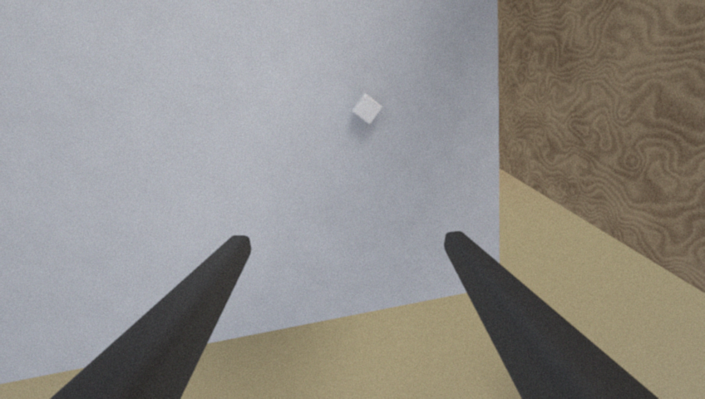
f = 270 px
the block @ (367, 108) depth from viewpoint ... 27.8 cm
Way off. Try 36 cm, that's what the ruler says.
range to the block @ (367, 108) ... 36 cm
